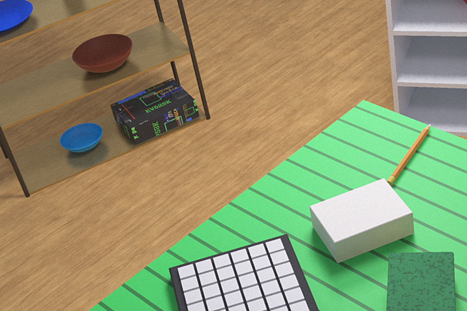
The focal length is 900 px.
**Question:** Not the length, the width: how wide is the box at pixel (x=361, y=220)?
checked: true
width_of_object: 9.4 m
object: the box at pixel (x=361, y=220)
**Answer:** I think there's been a mix-up: it looks like 9.4 cm, not 9.4 m.

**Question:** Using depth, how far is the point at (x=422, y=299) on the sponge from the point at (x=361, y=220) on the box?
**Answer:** ~13.1 cm.

